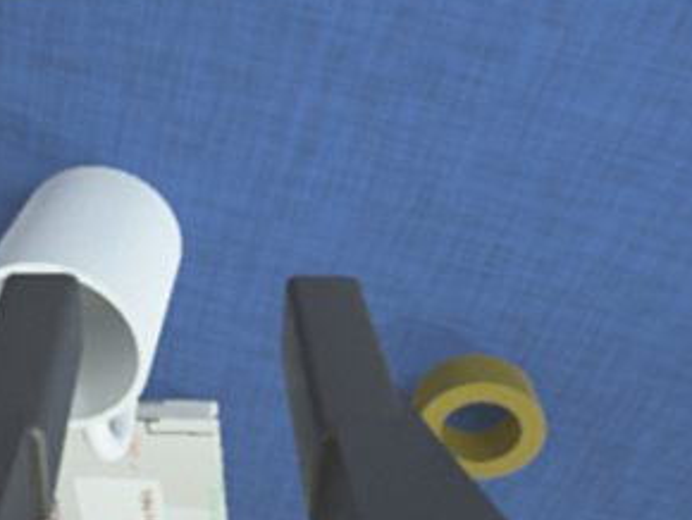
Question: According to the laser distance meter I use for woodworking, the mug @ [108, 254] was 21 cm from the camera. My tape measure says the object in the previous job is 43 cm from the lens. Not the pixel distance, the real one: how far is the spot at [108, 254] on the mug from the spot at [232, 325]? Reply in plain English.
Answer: The distance from the spot at [108, 254] on the mug to the spot at [232, 325] is 8 cm.

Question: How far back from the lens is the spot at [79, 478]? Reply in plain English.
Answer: The distance between the lens and the spot at [79, 478] is 30 cm.

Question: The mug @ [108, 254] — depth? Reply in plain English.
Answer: The z-distance from the camera to the mug @ [108, 254] is 21 cm.

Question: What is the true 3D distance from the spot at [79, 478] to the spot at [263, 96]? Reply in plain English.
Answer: The straight-line distance between the spot at [79, 478] and the spot at [263, 96] is 16 cm.

